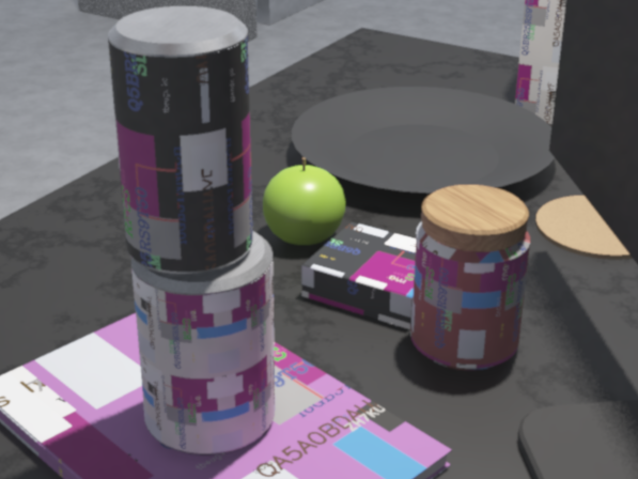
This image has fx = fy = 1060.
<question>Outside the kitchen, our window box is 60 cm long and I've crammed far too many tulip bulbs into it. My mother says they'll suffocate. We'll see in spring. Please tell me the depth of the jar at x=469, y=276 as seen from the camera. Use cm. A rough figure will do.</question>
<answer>Approx. 63 cm.</answer>
